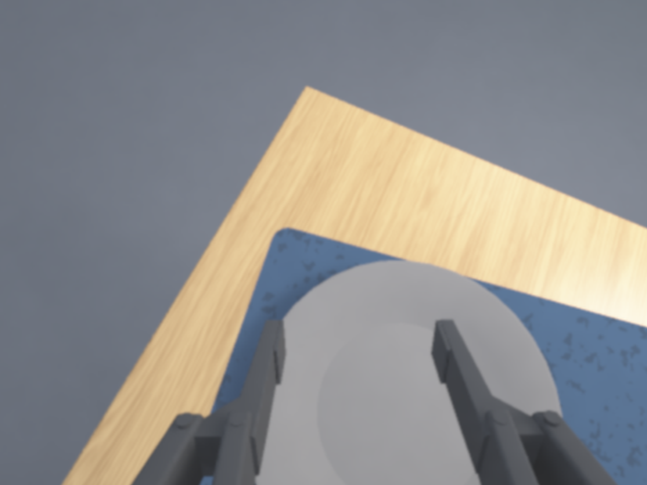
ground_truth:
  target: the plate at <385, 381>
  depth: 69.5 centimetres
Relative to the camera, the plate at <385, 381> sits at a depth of 69.5 centimetres.
